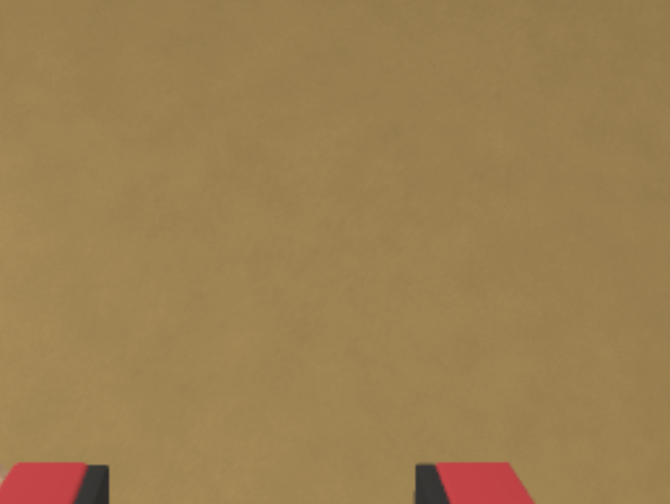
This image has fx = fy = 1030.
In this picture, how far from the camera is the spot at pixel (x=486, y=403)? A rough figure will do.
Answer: 119 cm
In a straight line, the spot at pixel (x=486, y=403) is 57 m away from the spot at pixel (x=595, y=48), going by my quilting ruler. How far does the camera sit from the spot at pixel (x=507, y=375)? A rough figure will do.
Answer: 121 cm
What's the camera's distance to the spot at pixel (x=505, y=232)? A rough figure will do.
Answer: 130 cm
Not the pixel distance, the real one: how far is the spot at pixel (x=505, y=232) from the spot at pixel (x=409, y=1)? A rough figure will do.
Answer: 37 cm
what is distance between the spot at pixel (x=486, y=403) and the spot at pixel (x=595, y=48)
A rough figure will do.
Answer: It looks closer to 57 cm, so I'd double-check that 57 m.
